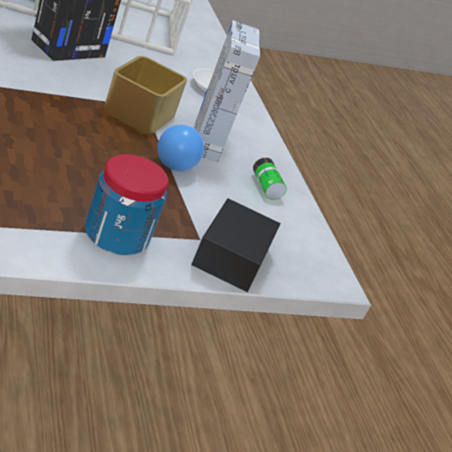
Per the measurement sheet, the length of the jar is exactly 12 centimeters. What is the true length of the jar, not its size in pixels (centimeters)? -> You said it's 12 centimeters.
